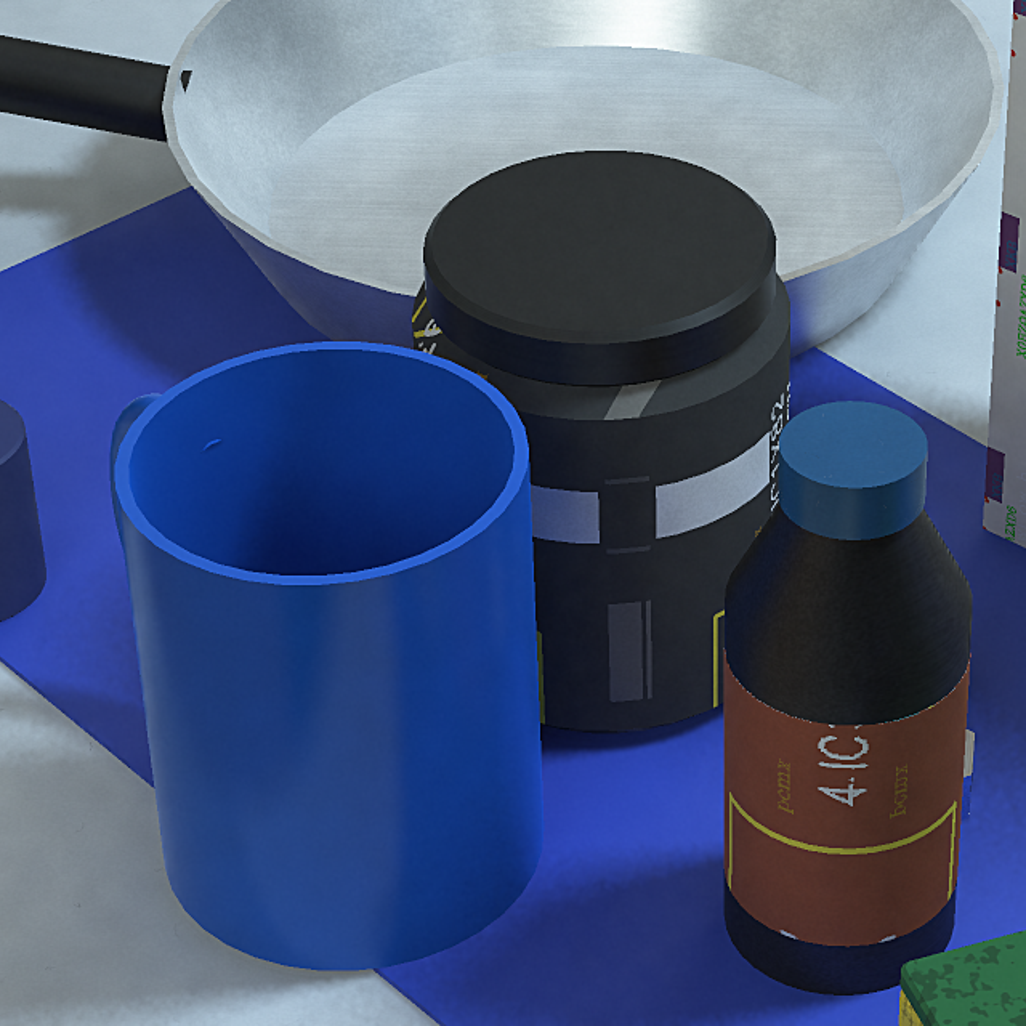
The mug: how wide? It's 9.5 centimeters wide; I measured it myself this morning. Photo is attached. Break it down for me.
Physical size = 9.5 cm (from the question)
Answer: 9.5 cm
